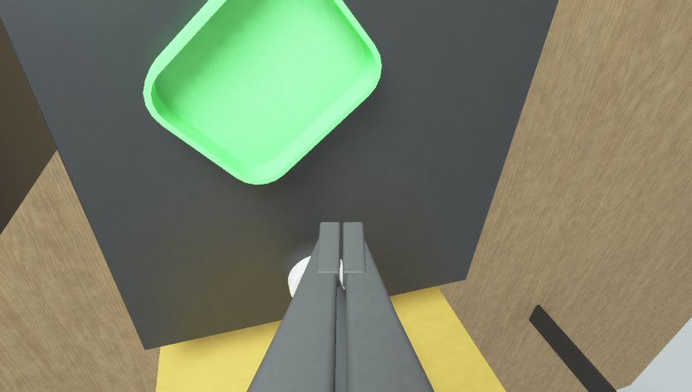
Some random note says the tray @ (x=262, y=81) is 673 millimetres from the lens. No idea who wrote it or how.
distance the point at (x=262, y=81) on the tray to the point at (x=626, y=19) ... 1905 millimetres
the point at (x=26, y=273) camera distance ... 1442 millimetres
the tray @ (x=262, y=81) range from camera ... 379 millimetres
